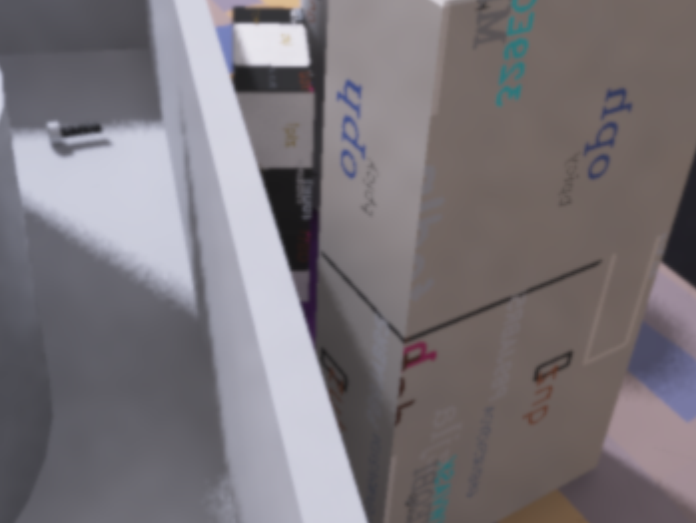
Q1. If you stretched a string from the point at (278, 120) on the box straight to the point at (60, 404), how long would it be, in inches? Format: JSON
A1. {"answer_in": 4.7}

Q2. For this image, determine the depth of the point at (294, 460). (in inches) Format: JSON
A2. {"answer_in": 6.2}

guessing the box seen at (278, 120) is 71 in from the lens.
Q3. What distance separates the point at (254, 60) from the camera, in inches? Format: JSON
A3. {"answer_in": 12.9}

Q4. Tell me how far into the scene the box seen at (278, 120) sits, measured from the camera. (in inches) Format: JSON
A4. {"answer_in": 12.6}

